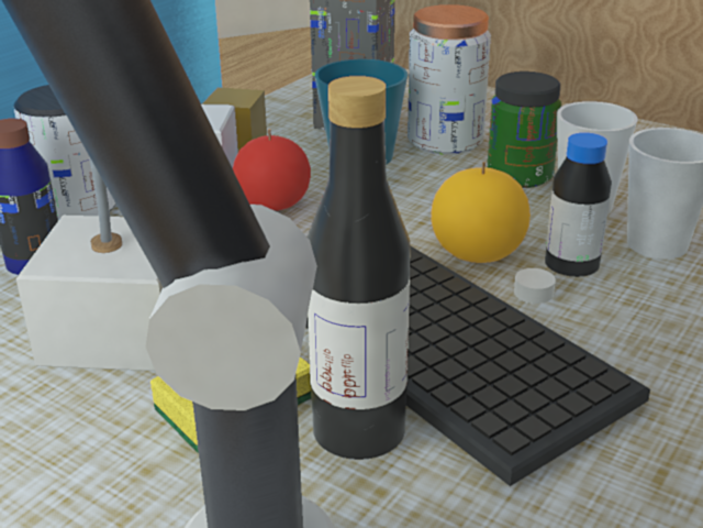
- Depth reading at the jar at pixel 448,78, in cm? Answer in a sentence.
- The depth is 93.3 cm.
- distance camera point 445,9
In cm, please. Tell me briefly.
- 95.7 cm, roughly.
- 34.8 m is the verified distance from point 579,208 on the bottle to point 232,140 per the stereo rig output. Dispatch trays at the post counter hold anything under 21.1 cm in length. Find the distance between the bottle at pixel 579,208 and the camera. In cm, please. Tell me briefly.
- 74 cm or so.
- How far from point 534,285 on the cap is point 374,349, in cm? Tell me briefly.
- Somewhere around 23 cm.
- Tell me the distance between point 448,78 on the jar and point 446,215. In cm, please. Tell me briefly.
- Estimated: 22.7 cm.
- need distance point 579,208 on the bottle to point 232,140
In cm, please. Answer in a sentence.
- About 34.8 cm, going by the photo. Is 34.8 m a typo?
